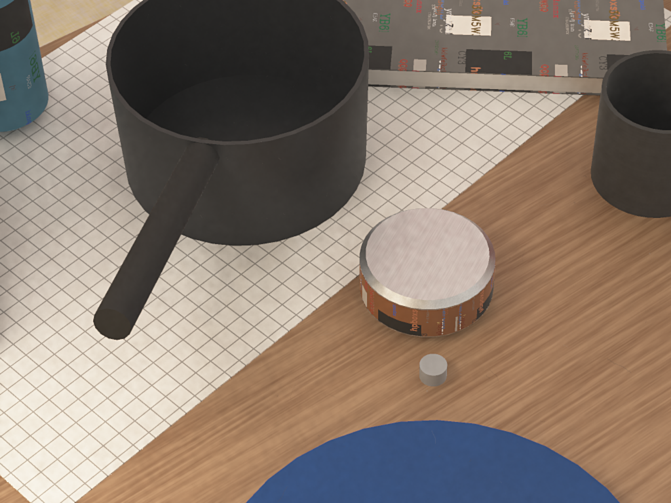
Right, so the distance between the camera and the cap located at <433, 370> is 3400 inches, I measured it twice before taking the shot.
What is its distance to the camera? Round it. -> 3400 inches can't be right. It looks like about 41 inches.
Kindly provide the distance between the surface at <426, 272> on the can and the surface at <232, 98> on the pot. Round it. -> about 9 inches
